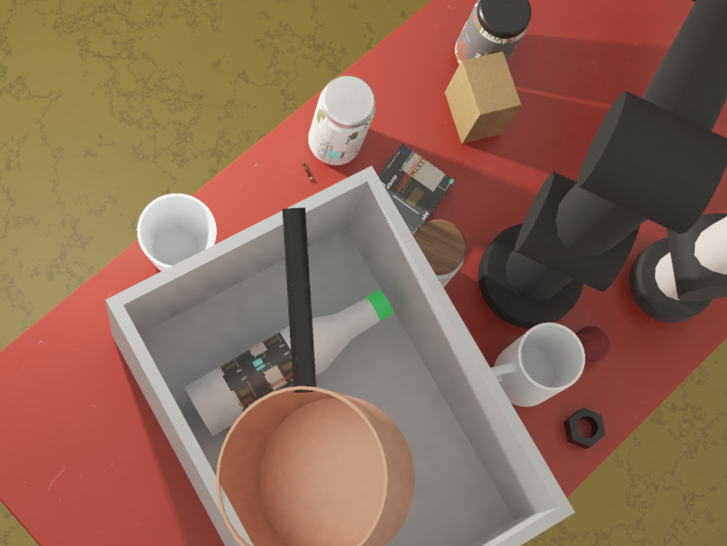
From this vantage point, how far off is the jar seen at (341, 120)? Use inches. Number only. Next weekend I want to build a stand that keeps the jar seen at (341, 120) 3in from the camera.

55

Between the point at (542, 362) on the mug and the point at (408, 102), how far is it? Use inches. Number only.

14

